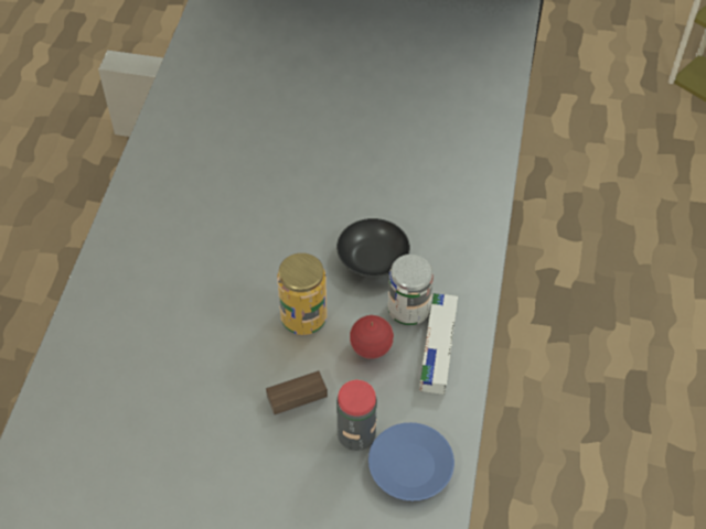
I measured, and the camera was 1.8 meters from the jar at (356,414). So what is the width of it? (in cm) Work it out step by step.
Distance = 180.0 cm (as stated)
Edges: (337, 415), (375, 415)
Size in the image = 375 - 337 = 38 px
Focal length ~ 1080 px
Actual size = distance * size in the image / focal length = 180.0 * 38 / 1080 = 6.3 cm
